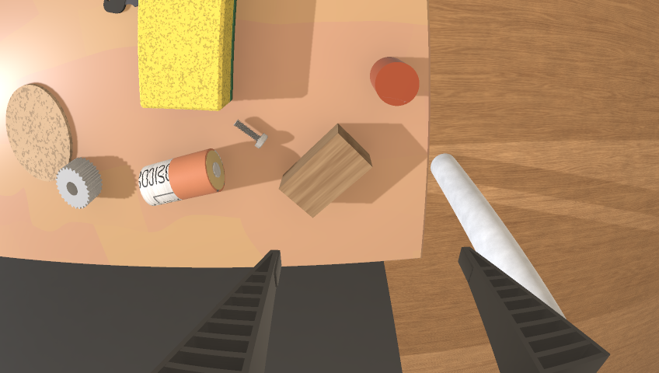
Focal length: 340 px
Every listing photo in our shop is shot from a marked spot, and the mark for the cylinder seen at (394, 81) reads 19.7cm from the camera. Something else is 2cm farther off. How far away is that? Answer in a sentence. Going by the figure you gave, it's 21.7cm.
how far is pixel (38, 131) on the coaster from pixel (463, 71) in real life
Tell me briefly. 101.5cm
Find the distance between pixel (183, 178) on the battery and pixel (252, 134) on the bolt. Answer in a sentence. I get 5.9cm.
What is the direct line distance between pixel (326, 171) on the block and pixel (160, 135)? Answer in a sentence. It comes to 13.5cm.
